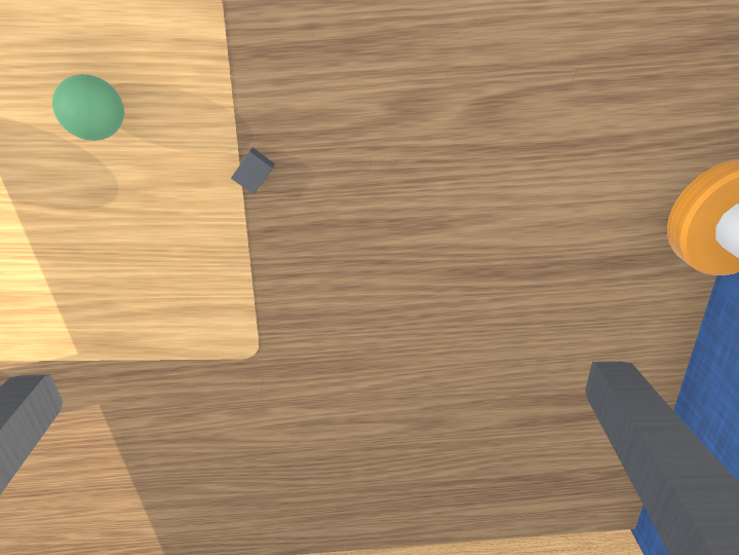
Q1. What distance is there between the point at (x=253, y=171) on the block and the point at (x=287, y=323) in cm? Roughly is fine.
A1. Around 14 centimetres

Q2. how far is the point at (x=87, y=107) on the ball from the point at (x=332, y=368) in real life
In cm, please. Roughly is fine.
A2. Around 28 centimetres

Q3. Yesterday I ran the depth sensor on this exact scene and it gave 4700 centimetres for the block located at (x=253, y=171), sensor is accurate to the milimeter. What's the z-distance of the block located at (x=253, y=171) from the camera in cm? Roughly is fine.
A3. It looks closer to 35 centimetres, so I'd double-check that 4700 centimetres.

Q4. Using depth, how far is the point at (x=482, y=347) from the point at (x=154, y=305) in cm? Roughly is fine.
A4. Around 28 centimetres

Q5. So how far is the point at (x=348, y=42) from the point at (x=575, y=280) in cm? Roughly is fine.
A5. Around 26 centimetres

